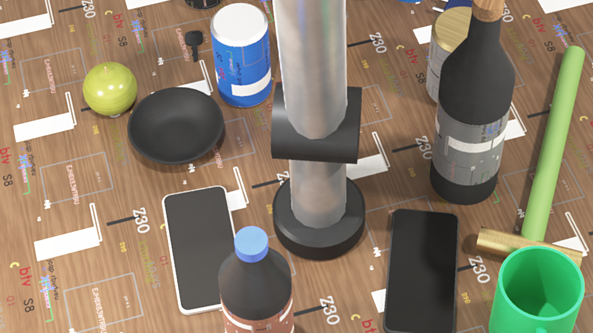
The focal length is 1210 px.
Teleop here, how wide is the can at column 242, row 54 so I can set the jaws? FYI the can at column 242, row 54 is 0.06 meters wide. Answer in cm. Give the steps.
True size = 6.0 cm (from the question)
No estimate is needed, so the answer is 6.0 cm.
